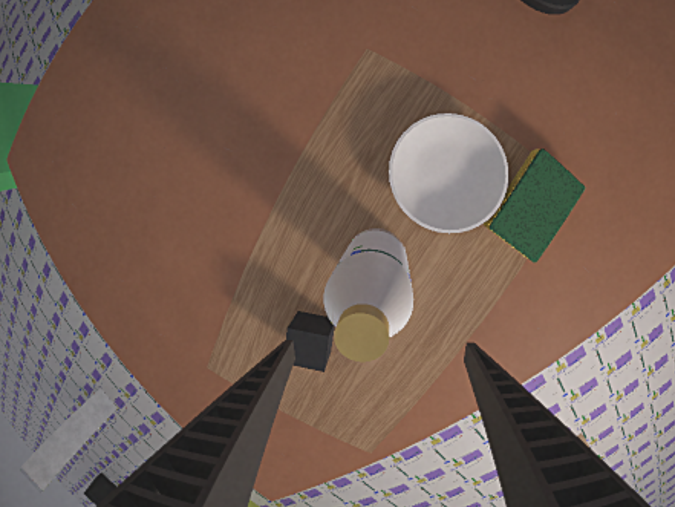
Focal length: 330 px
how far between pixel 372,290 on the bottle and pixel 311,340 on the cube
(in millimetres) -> 157 mm
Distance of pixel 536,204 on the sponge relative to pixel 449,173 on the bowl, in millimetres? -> 92 mm
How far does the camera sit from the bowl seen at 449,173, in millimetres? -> 308 mm
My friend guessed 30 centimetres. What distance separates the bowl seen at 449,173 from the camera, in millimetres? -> 308 mm
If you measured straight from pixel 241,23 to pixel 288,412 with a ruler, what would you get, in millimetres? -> 491 mm
